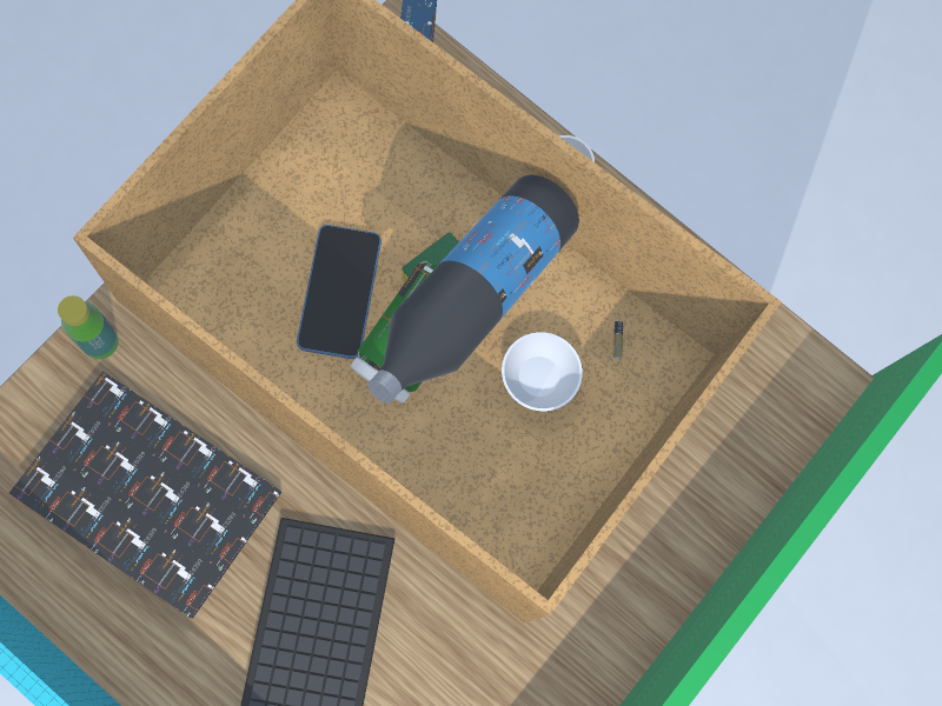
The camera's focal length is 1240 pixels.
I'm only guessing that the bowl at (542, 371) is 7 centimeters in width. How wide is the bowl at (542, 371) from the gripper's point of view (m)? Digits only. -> 0.09
